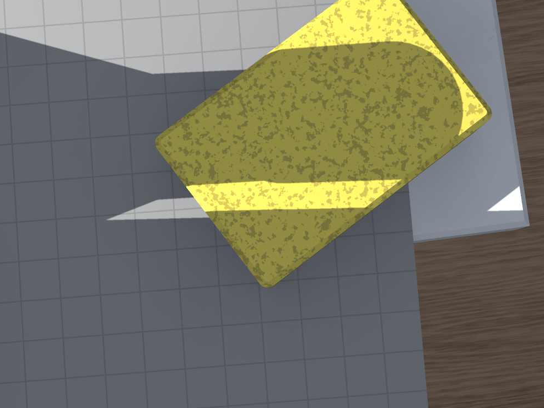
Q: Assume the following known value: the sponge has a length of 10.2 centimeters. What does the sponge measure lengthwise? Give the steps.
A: True span ≈ 10.2 cm (as stated)
Answer: 10.2 cm
